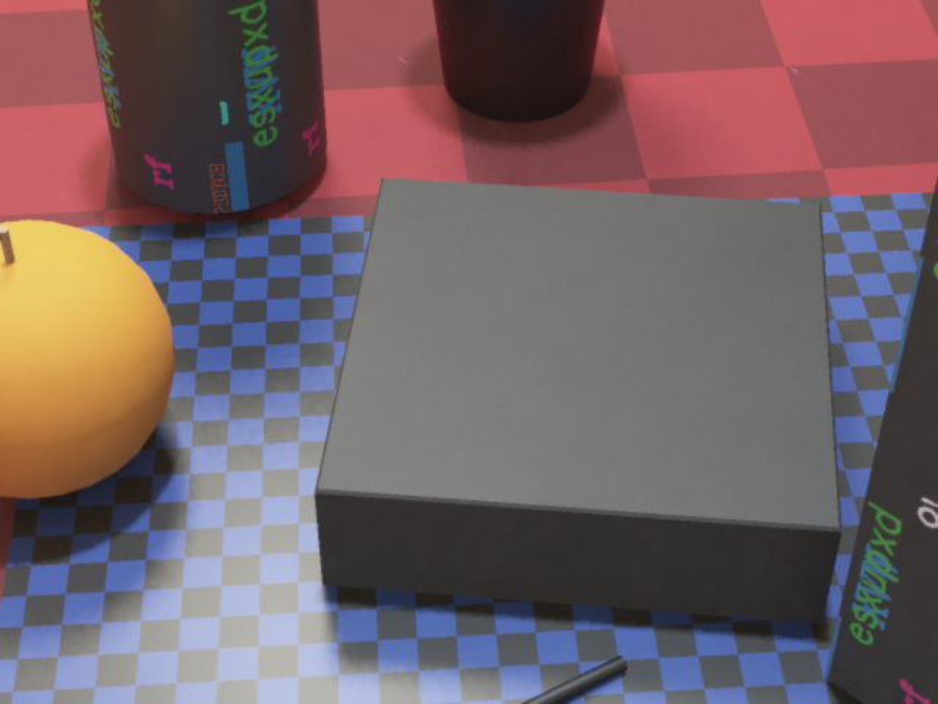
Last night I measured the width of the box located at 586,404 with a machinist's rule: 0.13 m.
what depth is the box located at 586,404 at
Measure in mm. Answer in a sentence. It's 475 millimeters away.
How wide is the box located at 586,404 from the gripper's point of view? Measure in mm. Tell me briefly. 130 millimeters wide.
